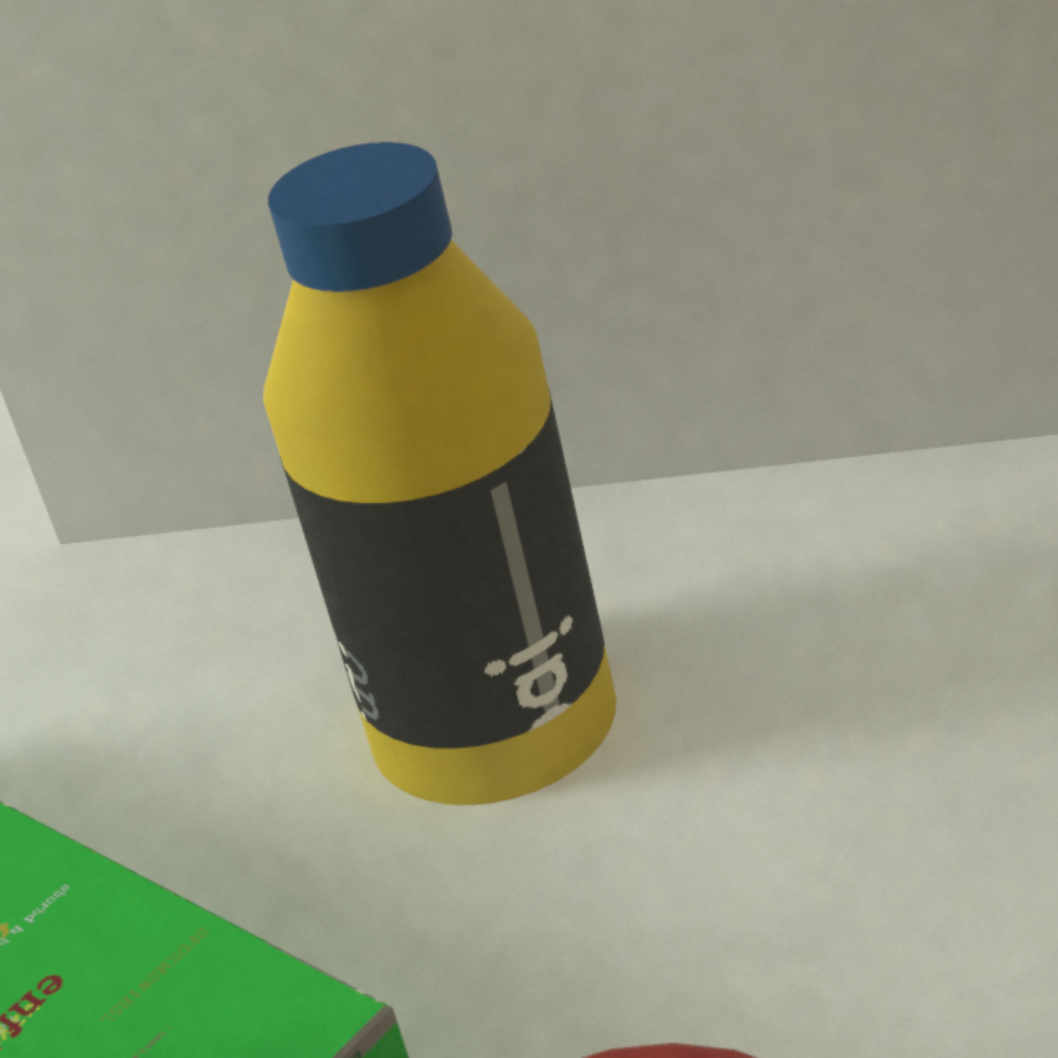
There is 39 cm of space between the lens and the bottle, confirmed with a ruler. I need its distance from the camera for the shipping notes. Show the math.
Depth ≈ 39.0 cm (your figure)
There's nothing to calculate: the depth is 39.0 cm.
